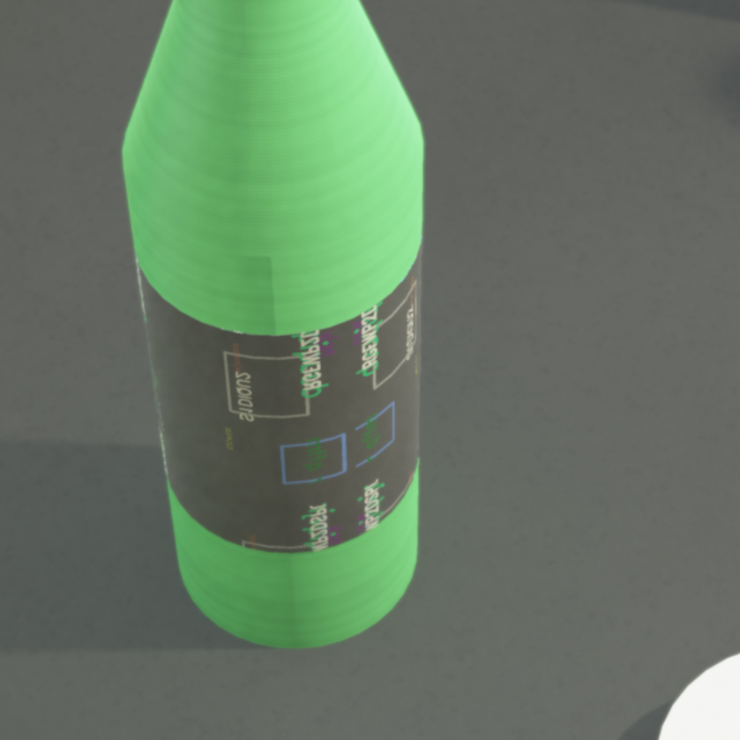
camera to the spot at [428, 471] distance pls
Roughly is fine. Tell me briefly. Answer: Somewhere near 53 centimetres.
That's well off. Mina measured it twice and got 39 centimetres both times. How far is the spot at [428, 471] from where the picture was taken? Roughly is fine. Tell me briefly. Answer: 39 centimetres from the camera.
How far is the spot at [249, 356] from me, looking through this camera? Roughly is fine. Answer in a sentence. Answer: The camera is 30 centimetres from the spot at [249, 356].
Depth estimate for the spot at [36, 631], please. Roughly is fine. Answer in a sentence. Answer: The camera is 37 centimetres from the spot at [36, 631].
